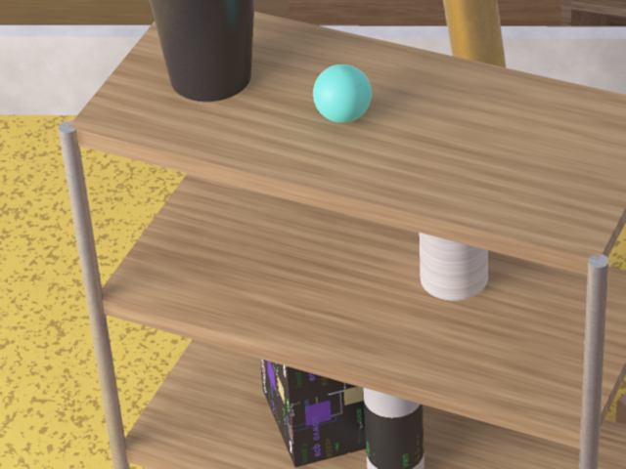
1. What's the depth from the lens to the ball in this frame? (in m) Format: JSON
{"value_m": 1.49}
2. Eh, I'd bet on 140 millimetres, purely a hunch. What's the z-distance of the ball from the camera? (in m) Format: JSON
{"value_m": 1.49}
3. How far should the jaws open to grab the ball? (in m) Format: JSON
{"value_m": 0.04}
